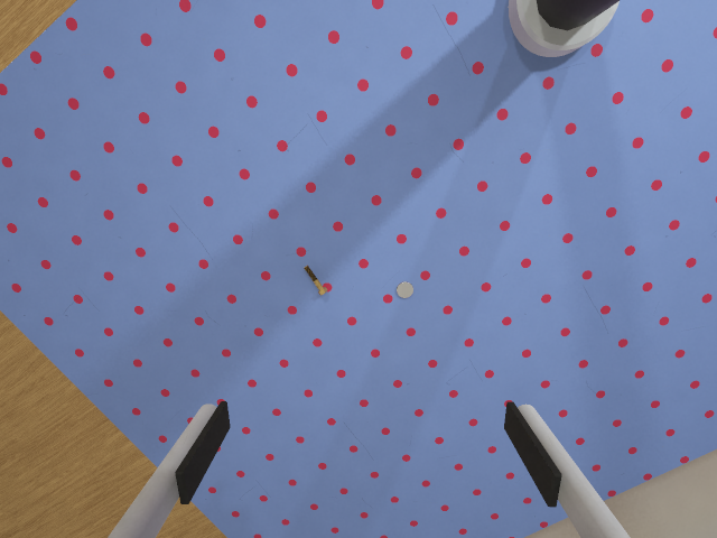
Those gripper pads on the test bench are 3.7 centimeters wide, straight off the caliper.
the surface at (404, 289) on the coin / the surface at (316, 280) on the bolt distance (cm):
9.9
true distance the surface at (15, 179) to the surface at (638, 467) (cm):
80.8
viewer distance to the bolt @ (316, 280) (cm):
37
